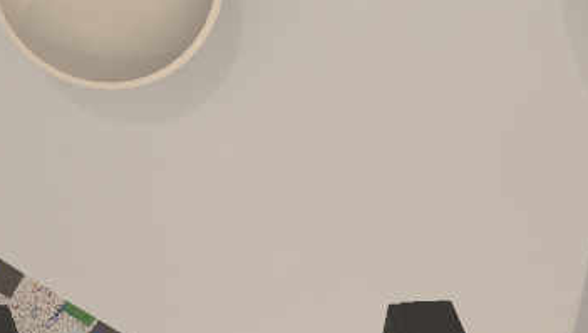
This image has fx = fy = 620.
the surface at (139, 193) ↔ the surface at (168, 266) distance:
4.8 cm.
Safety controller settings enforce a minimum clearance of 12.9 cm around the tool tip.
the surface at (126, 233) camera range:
31.4 cm.
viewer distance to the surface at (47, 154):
29.2 cm.
